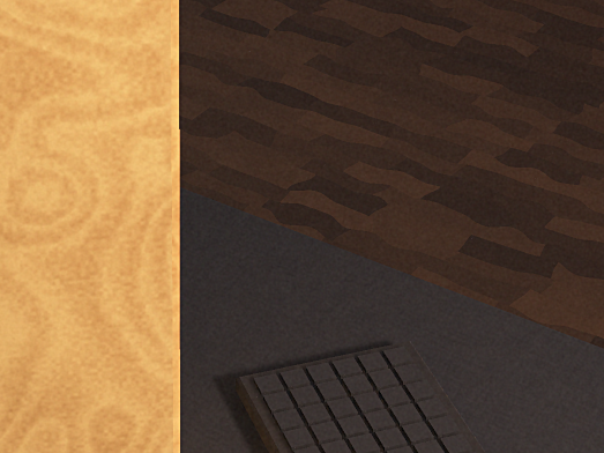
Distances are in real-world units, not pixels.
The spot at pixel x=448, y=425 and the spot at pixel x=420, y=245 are 183.8 cm apart.
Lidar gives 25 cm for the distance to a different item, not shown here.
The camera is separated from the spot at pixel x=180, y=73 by 341.6 cm.
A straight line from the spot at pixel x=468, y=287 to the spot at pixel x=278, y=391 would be 174 cm long.
